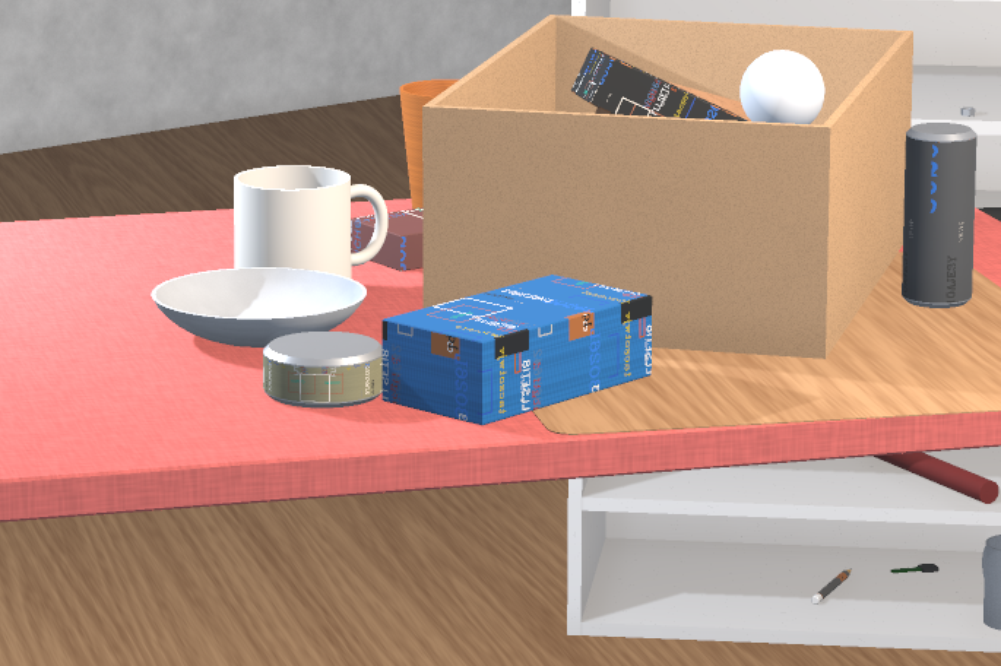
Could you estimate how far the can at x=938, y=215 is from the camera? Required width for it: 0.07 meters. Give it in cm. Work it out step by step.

True span ~ 5.2 cm
Edge pixels: (903, 214), (973, 216)
Apparent span = sqrt((973 - 903)**2 + (216 - 214)**2) = 70 px
Focal length ~ 4060 px
Distance from the camera = focal length * true span / apparent span = 4060 * 5.2 / 70 = 301.6 cm
